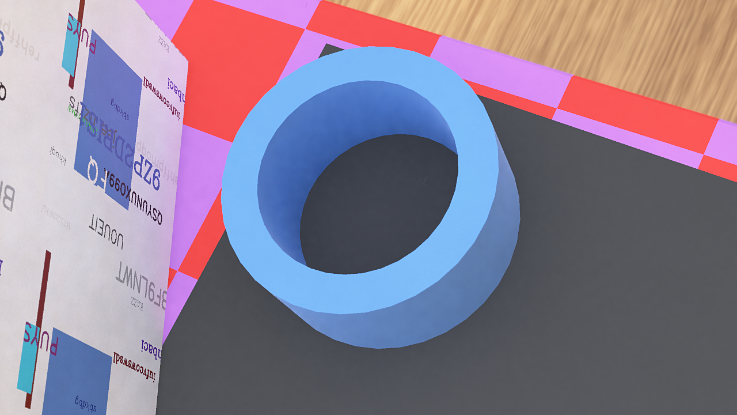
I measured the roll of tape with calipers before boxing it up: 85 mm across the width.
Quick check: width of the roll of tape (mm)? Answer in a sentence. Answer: The answer is 85 mm.
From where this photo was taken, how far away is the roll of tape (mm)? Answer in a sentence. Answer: That's 336 mm.
